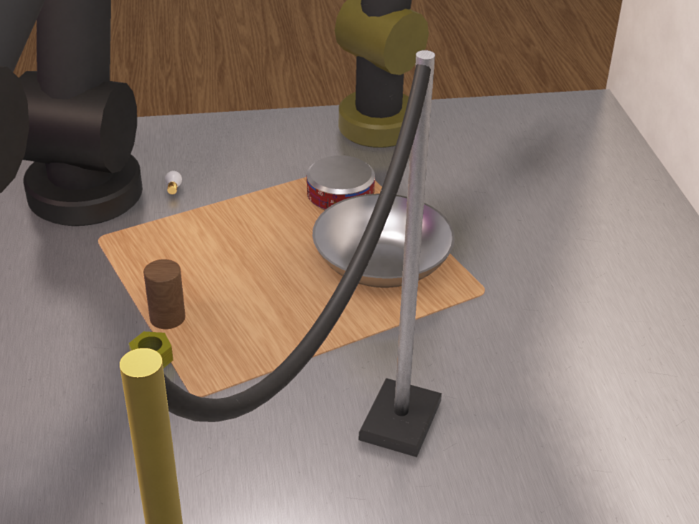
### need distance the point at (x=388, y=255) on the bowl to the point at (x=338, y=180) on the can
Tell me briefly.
Roughly 12.8 centimeters.

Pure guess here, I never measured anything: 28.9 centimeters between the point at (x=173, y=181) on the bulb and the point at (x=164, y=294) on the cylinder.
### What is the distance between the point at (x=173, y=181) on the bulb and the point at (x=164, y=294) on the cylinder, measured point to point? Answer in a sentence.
They're about 26.5 centimeters apart.

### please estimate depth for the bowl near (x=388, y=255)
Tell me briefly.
122 centimeters from the camera.

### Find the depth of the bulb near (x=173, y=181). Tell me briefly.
Estimated at 131.4 centimeters.

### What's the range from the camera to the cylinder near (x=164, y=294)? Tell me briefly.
Looks like 108.8 centimeters.

